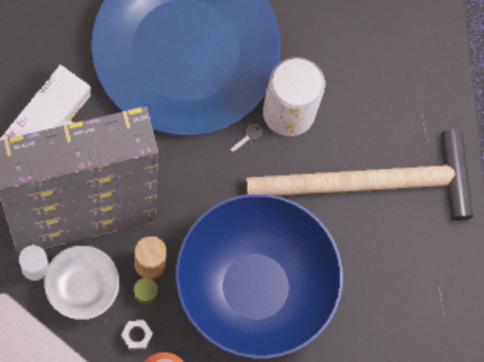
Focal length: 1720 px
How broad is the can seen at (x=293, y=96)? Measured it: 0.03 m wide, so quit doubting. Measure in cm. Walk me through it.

Actual size ≈ 3.0 cm (your figure)
Answer: 3.0 cm
